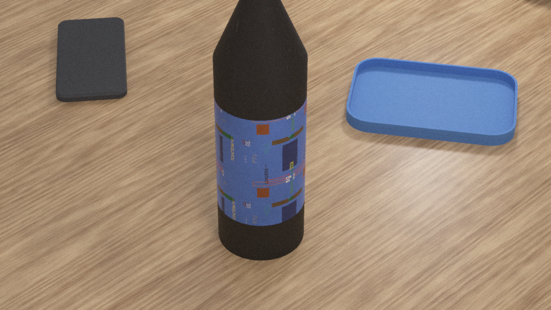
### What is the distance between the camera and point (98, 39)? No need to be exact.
Around 1.33 metres.

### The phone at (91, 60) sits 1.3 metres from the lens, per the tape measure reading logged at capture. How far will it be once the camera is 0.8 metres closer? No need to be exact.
0.5 metres.

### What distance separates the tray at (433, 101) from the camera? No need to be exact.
Around 1.25 metres.

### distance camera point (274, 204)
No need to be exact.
Around 1.03 metres.

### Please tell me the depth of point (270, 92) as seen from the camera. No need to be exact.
Around 0.96 metres.

